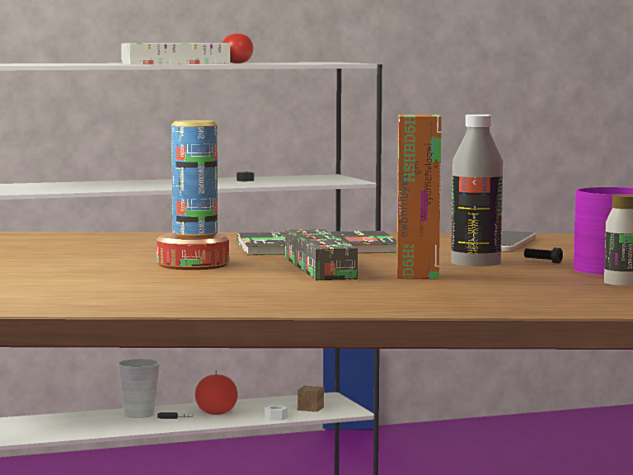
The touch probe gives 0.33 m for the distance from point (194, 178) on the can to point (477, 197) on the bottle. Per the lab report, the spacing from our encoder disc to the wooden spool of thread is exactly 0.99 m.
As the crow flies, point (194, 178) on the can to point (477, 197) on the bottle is 0.33 m.
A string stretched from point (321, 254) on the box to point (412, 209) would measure 0.11 m.
